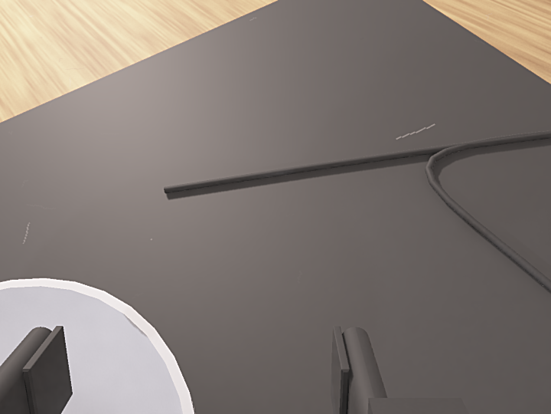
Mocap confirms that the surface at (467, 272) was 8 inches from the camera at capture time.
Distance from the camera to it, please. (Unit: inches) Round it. 8
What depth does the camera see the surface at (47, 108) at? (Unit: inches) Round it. 12
